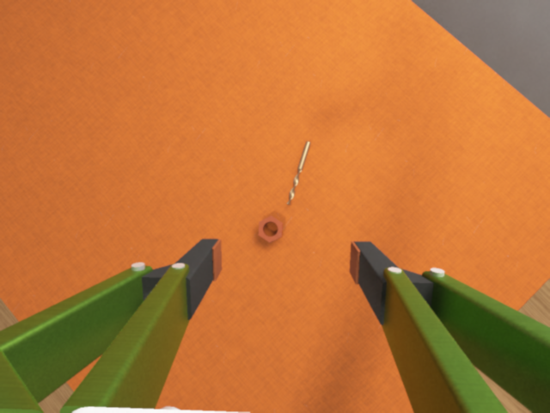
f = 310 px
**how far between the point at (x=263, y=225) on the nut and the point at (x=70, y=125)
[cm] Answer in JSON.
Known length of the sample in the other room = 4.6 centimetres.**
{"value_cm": 33.9}

